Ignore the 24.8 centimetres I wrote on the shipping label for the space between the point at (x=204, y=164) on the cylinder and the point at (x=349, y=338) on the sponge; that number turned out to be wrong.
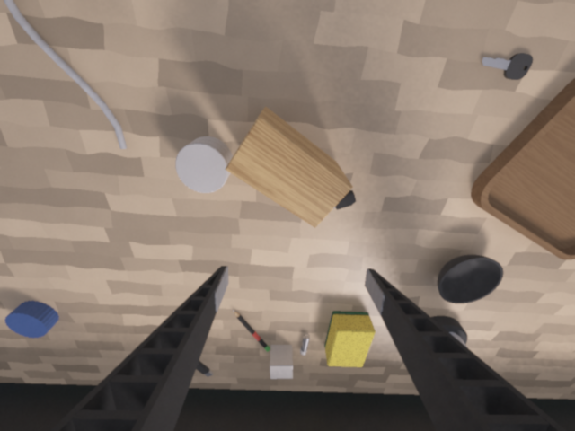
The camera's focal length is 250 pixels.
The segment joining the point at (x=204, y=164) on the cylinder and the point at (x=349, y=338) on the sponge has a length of 30.6 centimetres.
